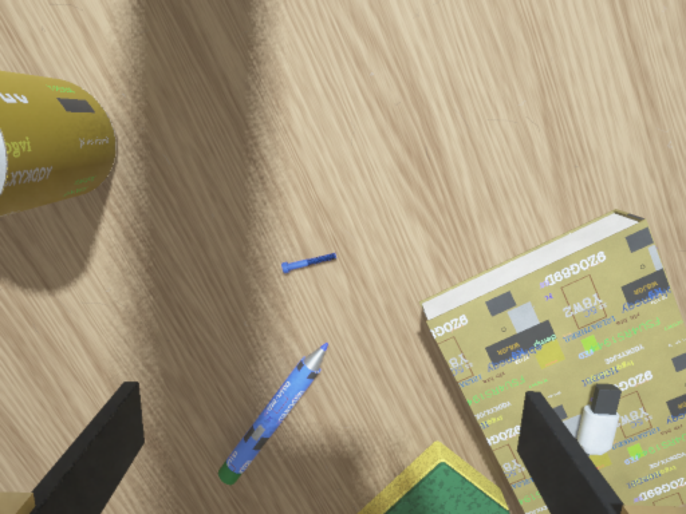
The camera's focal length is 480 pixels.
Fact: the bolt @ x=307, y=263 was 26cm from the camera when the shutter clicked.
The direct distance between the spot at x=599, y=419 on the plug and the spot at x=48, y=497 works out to 25.4cm.
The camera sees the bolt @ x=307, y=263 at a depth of 26cm.
